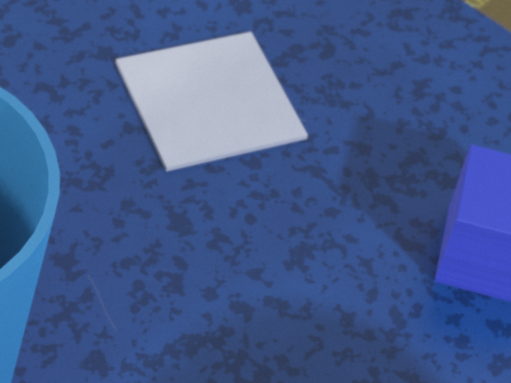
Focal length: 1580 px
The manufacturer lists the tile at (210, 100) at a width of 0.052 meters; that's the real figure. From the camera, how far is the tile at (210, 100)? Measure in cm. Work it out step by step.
Actual size ≈ 5.2 cm, as given
Edge pixels: (140, 115), (279, 83)
Apparent size = √((279 − 140)² + (115 − 83)²) = 143 px
Depth = focal length × actual size ÷ apparent size = 1580 × 5.2 ÷ 143 = 57.5 cm
